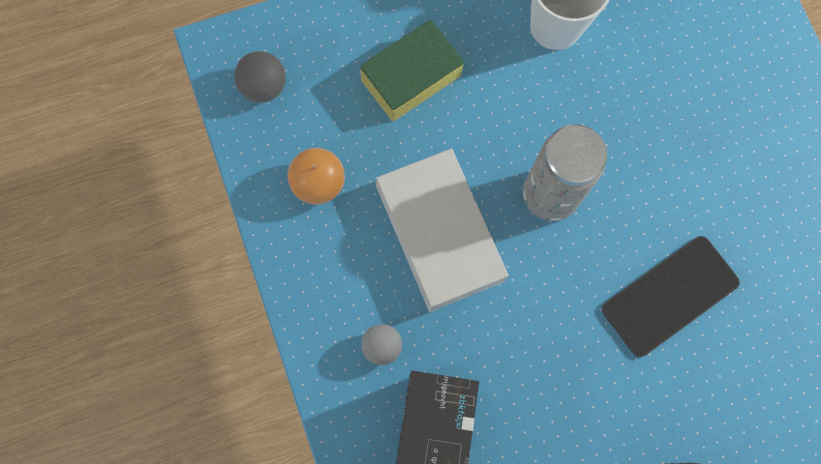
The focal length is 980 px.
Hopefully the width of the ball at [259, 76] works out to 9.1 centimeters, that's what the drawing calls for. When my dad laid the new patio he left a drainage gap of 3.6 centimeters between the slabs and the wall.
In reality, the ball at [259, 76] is 5.4 centimeters wide.
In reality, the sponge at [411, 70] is 7 centimeters wide.
